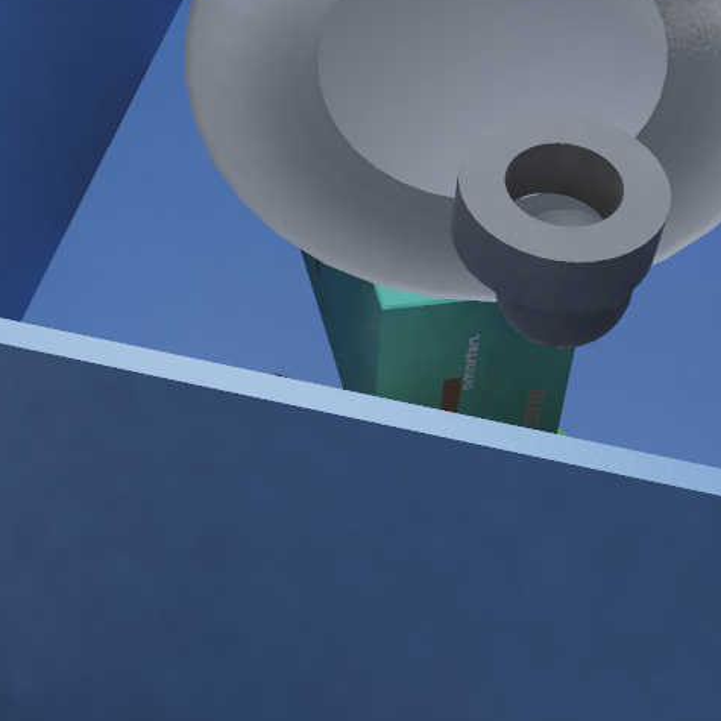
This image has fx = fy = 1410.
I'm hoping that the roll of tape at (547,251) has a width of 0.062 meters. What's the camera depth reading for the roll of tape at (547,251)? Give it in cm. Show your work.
Real span ≈ 5.5 cm
Endpoints: (456, 191), (661, 232)
Span in the image = sqrt((661 - 456)^2 + (232 - 191)^2) = 209 px
Distance = focal length * real span / span in the image = 1410 * 5.5 / 209 = 37.1 cm
